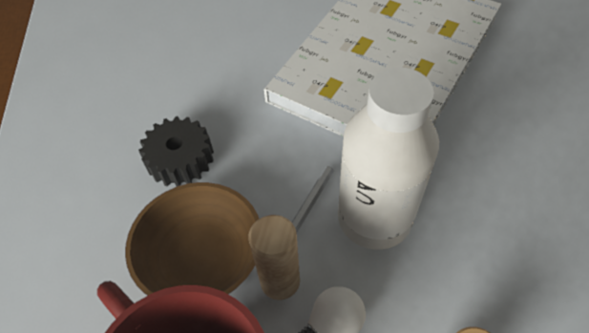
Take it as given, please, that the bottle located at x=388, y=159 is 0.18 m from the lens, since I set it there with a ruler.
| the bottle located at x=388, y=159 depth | 0.18 m |
